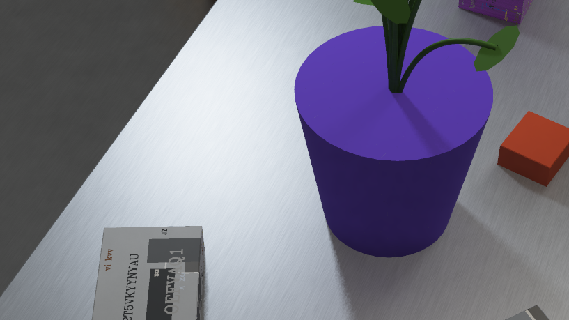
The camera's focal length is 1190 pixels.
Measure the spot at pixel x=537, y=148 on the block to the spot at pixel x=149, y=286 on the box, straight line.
0.324 m
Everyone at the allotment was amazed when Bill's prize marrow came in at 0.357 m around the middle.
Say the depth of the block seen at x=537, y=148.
0.942 m
